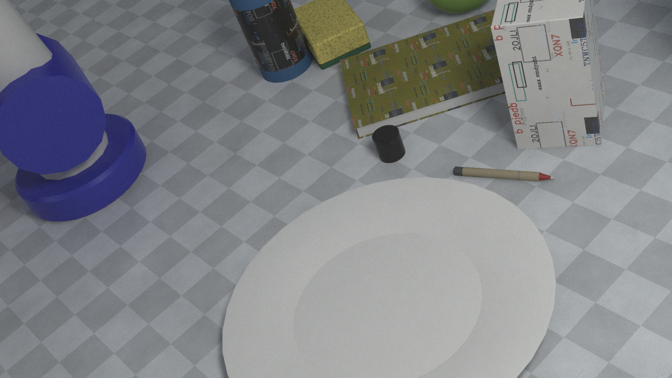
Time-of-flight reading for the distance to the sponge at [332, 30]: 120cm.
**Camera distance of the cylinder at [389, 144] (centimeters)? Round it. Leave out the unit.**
101

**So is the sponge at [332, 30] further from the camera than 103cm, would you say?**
yes

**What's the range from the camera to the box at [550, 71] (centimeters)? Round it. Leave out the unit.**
90

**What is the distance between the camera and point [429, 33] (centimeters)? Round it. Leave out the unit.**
117

